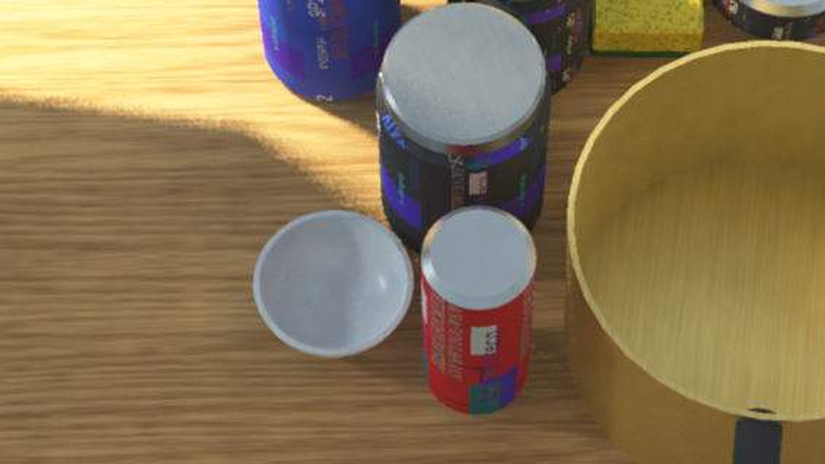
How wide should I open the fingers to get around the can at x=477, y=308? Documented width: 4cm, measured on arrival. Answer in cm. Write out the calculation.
Real span ≈ 4.0 cm, as given
There's nothing to calculate: the width is 4.0 cm.
